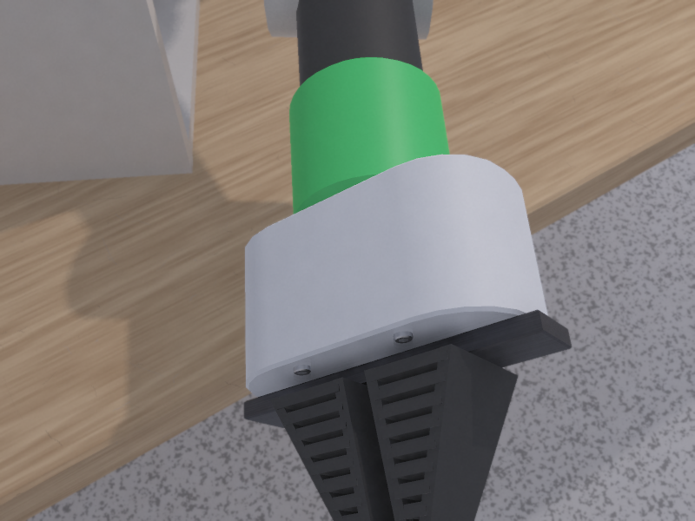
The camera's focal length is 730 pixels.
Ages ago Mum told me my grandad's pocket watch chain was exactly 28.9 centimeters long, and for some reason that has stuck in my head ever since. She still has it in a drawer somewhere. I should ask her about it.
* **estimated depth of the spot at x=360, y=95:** 22.2 centimeters
